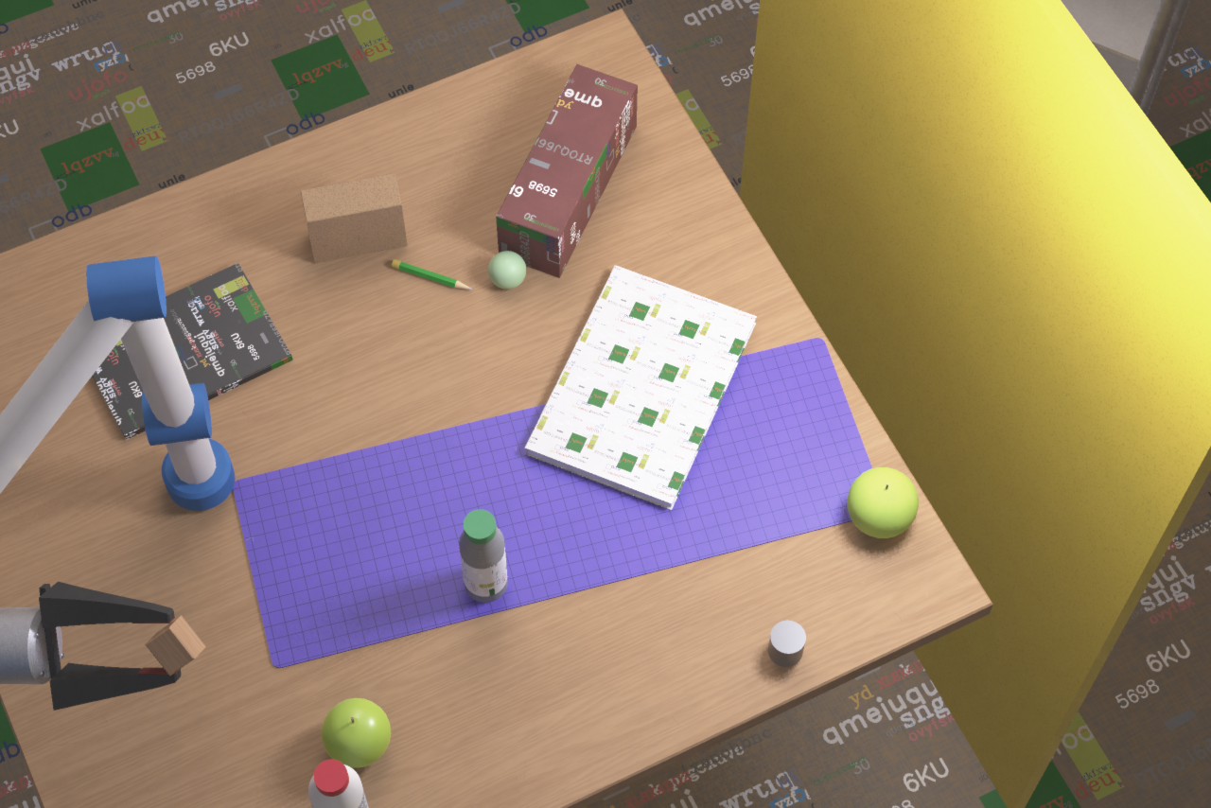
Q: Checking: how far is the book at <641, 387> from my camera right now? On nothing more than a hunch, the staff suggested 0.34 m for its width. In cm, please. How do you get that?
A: Physical size ≈ 16.0 cm
Opposite edges: (571, 354), (713, 417)
Size in pixels = √((713 − 571)² + (417 − 354)²) = 155 px
Focal length ≈ 2220 px
Distance from the camera = focal length × physical size / size in pixels = 2220 × 16.0 / 155 = 229.2 cm
